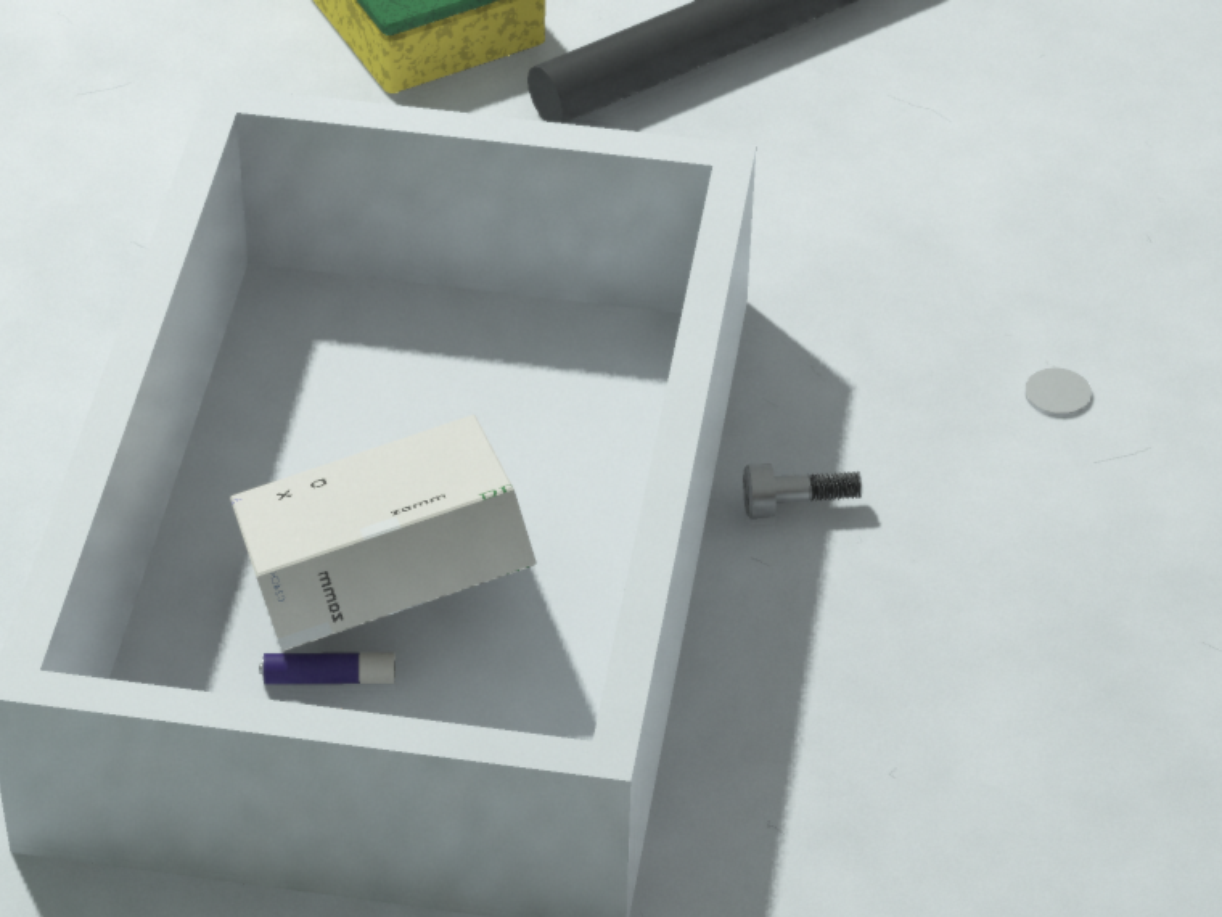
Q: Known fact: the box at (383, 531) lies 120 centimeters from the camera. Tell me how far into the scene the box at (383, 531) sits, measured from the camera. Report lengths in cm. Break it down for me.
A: Depth = 120.0 cm, as given
There's nothing to calculate: the depth is 120.0 cm.
